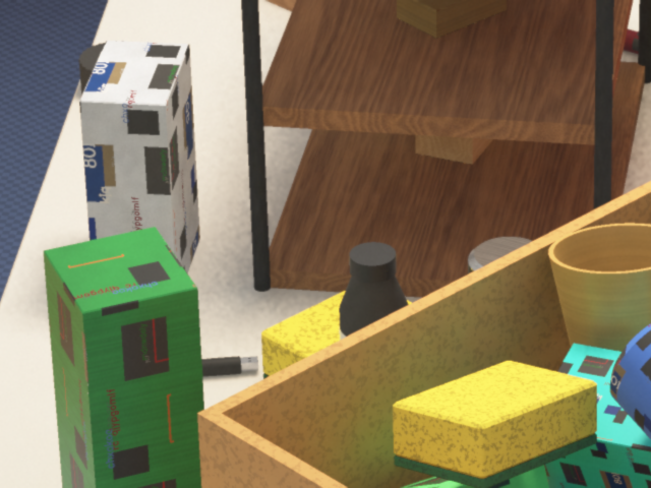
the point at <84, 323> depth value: 2.03 meters
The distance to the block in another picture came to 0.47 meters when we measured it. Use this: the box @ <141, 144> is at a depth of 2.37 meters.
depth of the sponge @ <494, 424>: 1.96 meters
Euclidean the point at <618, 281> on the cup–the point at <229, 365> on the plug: 0.36 meters
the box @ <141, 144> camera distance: 2.37 meters
